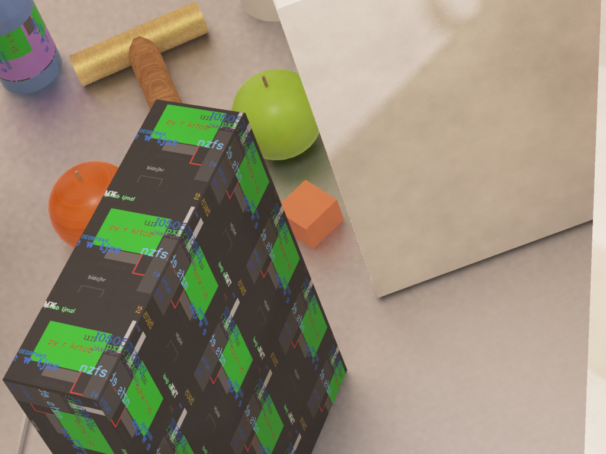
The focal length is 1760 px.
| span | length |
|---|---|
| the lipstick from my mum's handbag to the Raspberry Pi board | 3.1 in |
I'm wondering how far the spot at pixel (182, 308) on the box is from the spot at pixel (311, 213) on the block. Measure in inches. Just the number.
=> 12.1
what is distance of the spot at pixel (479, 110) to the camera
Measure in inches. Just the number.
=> 43.4
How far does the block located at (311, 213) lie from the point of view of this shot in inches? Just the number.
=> 49.2
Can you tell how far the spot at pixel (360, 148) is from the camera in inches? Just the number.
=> 43.3
